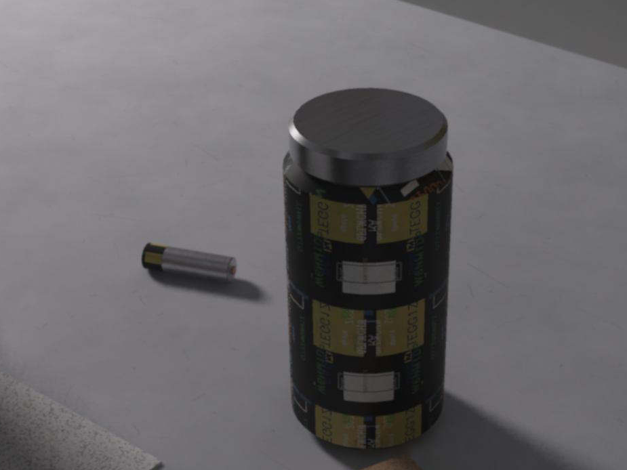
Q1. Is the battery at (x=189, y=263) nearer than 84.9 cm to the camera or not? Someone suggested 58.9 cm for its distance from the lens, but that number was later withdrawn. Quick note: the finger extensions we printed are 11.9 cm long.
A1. yes

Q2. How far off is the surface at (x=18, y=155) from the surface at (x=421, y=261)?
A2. 38.4 cm

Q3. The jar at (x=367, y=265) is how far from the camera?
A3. 50.4 cm

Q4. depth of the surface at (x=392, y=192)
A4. 49.1 cm

